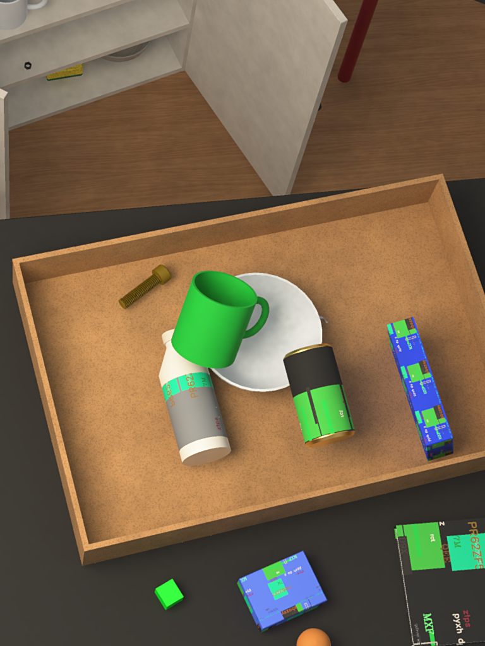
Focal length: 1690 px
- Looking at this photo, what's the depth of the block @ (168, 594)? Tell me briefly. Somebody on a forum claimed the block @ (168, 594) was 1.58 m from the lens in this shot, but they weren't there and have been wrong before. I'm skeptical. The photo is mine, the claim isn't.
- I'd estimate 2.12 m.
